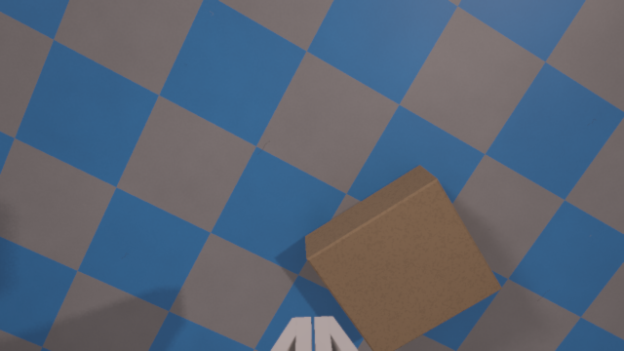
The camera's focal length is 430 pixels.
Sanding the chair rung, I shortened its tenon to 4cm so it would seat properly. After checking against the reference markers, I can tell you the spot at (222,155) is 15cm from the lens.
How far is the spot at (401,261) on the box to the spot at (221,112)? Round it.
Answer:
around 8cm
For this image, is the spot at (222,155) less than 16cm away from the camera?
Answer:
yes
